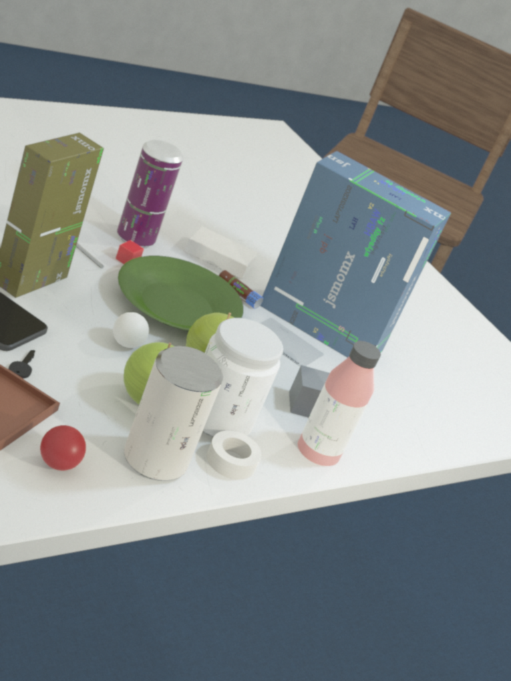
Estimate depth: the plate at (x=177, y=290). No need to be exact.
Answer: 53 inches, roughly.
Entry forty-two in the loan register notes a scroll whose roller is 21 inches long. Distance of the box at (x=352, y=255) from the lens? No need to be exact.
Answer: I'd say 51 inches.
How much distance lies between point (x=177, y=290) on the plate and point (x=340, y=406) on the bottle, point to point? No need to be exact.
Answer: I'd say 13 inches.
